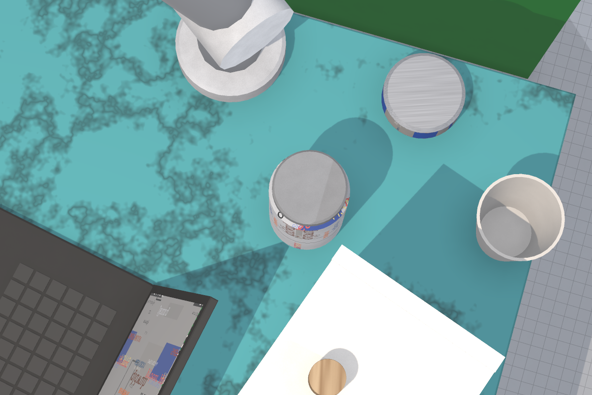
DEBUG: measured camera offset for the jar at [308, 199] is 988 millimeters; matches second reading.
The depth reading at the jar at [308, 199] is 988 millimeters.
